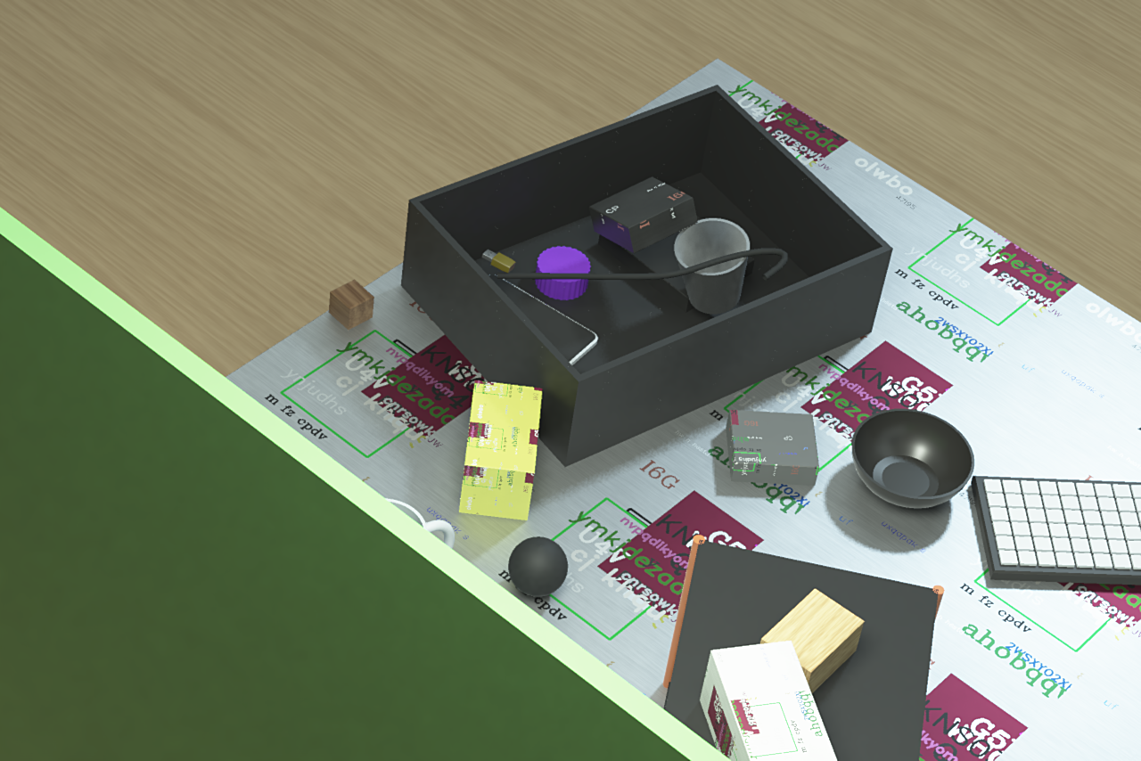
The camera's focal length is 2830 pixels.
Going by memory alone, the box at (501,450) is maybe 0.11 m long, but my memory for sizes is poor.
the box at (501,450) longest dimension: 0.13 m
